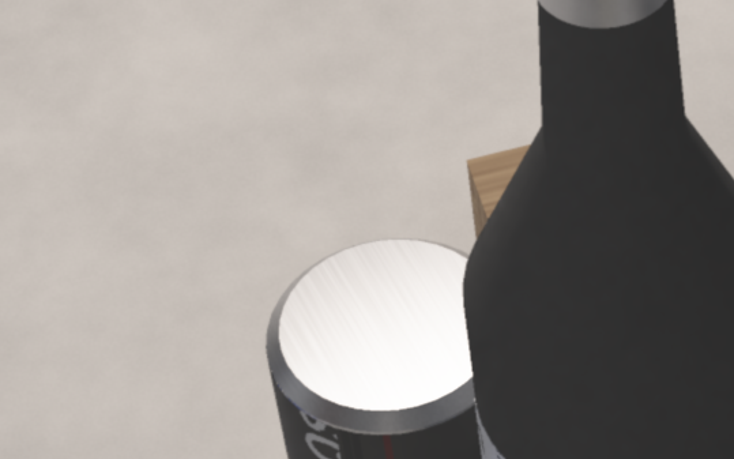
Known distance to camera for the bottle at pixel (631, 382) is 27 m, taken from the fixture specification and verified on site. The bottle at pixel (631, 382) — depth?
I think there's been a mix-up: it looks like 26.7 inches, not 27 m.
